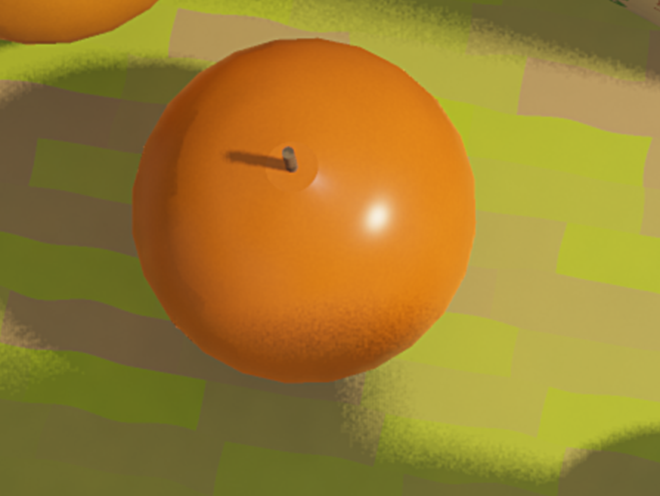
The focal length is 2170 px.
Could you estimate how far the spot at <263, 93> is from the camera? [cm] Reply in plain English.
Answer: The range from the camera to the spot at <263, 93> is 44.5 cm.
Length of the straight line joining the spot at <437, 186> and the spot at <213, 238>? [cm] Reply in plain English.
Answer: The distance from the spot at <437, 186> to the spot at <213, 238> is 4.7 cm.
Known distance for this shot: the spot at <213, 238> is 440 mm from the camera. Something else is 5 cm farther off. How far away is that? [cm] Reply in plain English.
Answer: That would be 49 cm.
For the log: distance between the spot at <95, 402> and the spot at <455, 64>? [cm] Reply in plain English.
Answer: Taking depth into account, the spot at <95, 402> and the spot at <455, 64> are 11.6 cm apart.
